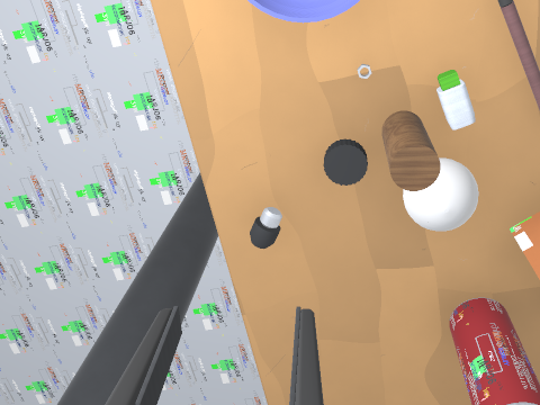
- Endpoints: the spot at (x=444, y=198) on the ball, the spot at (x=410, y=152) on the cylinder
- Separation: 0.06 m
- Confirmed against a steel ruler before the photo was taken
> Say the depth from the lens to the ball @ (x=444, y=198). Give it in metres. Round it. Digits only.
0.4
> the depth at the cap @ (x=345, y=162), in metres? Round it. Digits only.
0.44
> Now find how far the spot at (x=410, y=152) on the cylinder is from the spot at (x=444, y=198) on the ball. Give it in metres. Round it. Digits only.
0.06
